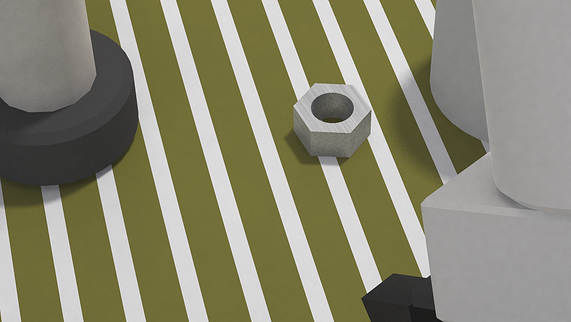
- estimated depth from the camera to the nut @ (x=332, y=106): 67 centimetres
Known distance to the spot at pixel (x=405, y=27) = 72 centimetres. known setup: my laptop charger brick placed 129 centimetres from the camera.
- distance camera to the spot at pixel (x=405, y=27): 72 centimetres
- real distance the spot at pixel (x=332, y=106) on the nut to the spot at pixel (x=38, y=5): 16 centimetres
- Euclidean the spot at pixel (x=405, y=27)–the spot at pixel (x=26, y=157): 21 centimetres
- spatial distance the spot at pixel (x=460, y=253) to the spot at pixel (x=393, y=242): 24 centimetres
